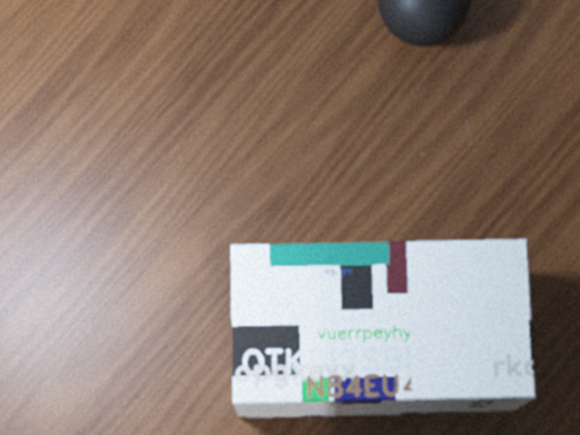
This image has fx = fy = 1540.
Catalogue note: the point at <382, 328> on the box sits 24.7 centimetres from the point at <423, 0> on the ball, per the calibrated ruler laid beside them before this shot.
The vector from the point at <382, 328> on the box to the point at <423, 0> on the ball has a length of 24.7 centimetres.
